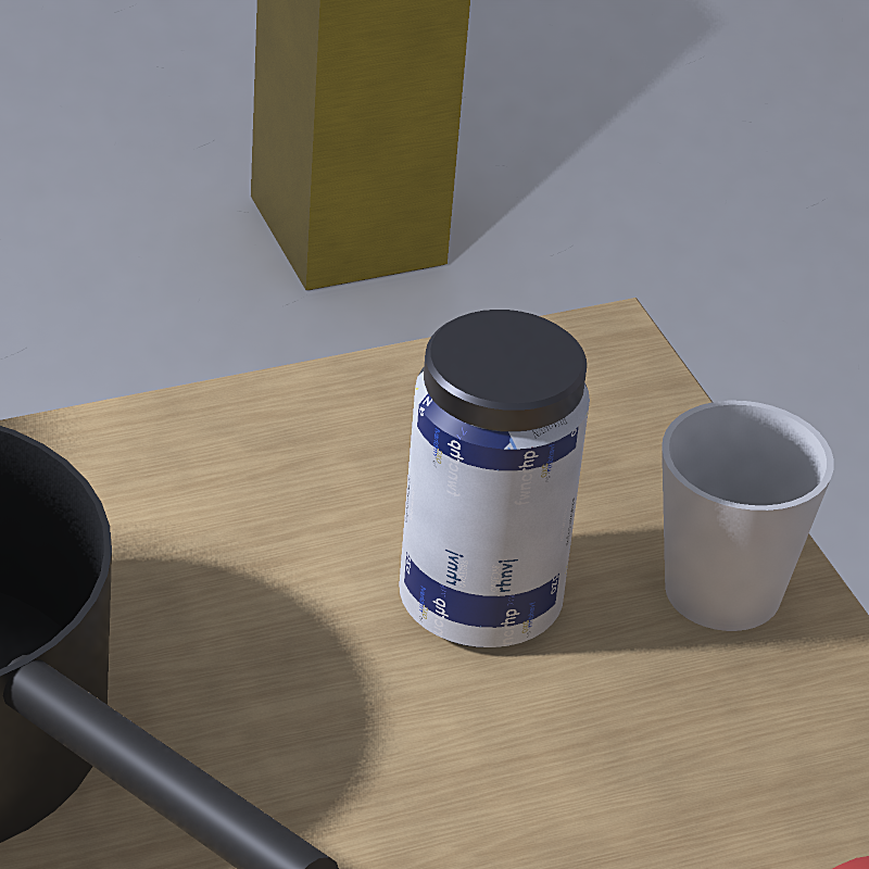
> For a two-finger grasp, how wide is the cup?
2.5 inches
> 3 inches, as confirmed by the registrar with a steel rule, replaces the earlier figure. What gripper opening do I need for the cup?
3 inches
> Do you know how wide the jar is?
3.3 inches
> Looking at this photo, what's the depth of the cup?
57.1 inches
